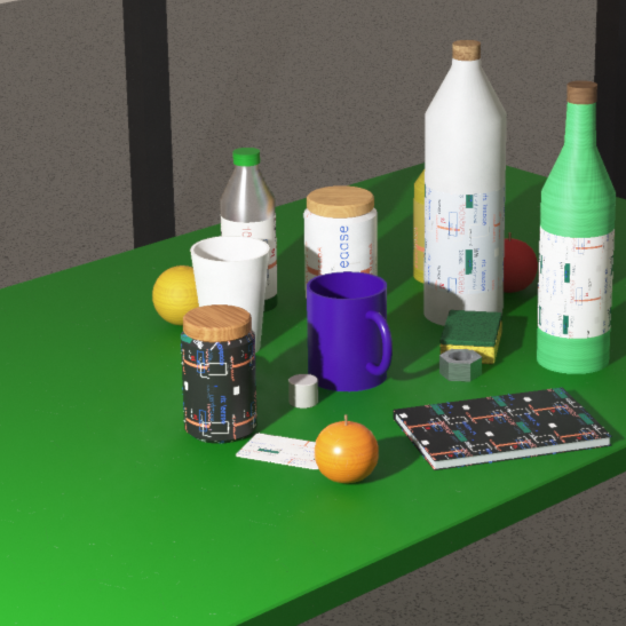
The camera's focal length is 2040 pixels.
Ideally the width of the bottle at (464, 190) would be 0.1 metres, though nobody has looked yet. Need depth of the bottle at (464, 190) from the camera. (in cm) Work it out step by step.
Real size ≈ 8.7 cm
Edges: (425, 183), (505, 183)
Size in pixels = 505 - 425 = 80 px
Distance = focal length * real size / size in pixels = 2040 * 8.7 / 80 = 221.8 cm
